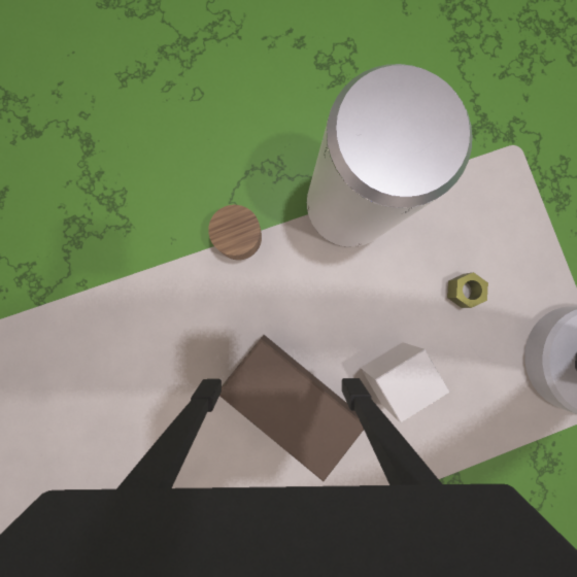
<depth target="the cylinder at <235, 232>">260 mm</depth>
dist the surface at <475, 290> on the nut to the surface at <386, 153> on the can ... 195 mm.
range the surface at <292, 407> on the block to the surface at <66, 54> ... 407 mm.
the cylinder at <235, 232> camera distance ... 260 mm.
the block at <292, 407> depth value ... 240 mm.
